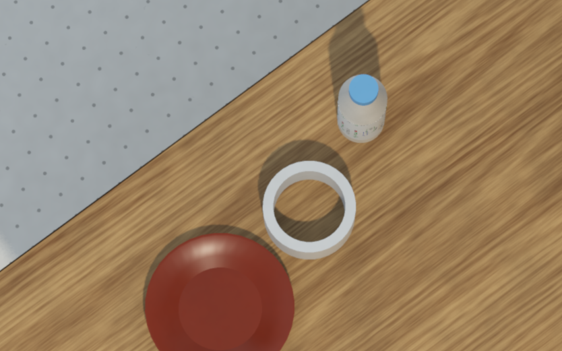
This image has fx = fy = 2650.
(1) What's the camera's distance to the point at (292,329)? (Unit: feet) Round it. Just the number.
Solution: 9
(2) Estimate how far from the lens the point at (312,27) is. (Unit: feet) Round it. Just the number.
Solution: 12
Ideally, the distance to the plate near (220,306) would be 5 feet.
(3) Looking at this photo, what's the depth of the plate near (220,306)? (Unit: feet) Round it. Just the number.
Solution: 9
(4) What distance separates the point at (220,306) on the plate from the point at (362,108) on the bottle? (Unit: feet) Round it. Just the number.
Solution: 1
